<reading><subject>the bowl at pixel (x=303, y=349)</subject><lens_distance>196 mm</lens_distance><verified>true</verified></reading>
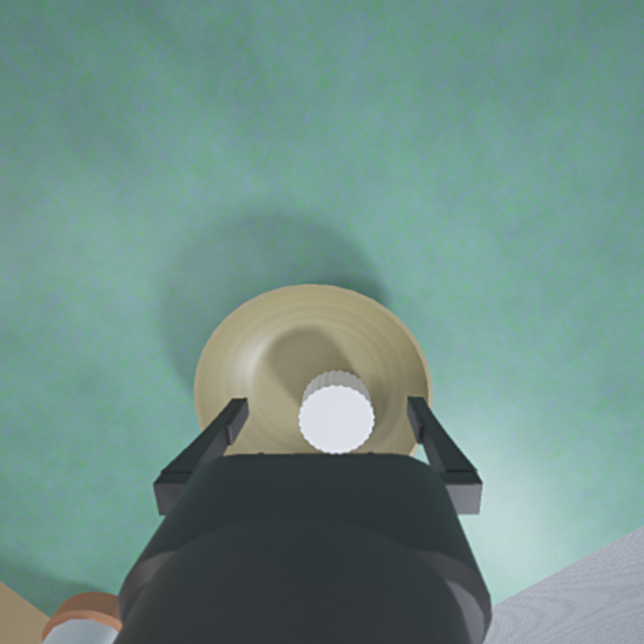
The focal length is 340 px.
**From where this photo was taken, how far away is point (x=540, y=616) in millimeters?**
Around 1127 mm.

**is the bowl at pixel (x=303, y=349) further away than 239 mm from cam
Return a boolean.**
False

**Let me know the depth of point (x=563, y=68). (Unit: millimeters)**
Around 163 mm.

